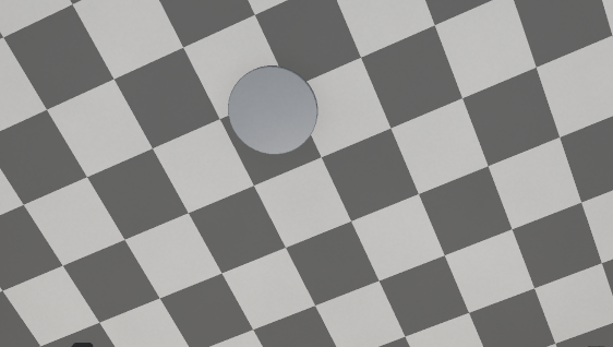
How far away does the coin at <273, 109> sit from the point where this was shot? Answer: About 0.133 m from the camera.
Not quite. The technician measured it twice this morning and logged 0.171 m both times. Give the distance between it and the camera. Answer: 0.171 m, going by the figure you gave.
